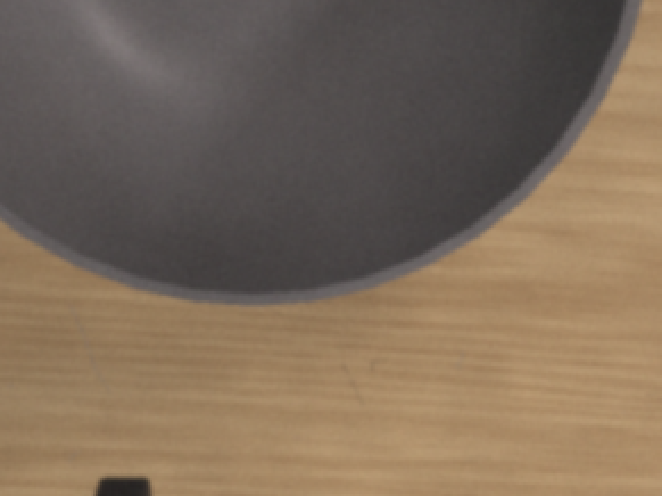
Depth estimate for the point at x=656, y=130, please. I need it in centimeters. About 25.4 cm
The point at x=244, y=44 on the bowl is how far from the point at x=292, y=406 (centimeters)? About 10.8 cm
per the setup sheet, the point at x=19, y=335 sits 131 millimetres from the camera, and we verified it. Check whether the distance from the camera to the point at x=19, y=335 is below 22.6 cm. Yes
